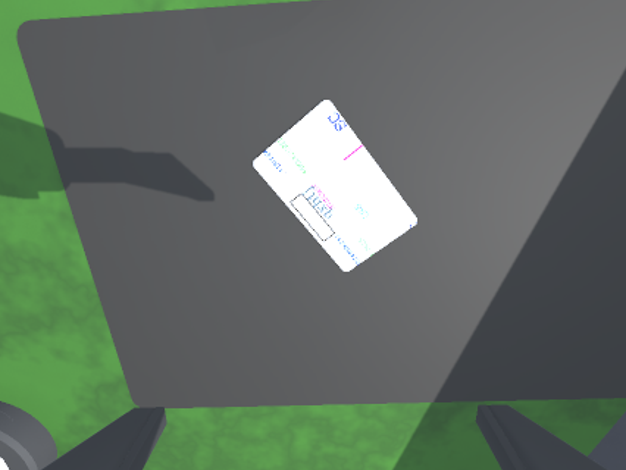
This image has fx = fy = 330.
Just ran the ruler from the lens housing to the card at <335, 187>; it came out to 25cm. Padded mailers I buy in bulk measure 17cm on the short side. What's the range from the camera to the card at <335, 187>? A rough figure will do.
25cm

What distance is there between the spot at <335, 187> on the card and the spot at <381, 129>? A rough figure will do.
5cm

